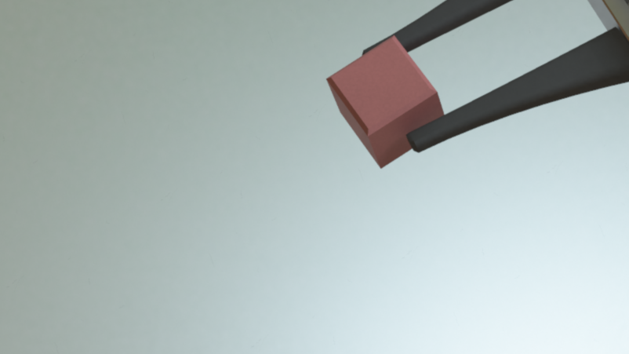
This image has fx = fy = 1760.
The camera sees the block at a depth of 52.4 centimetres.
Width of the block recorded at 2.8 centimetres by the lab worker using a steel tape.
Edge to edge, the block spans 2.8 centimetres.
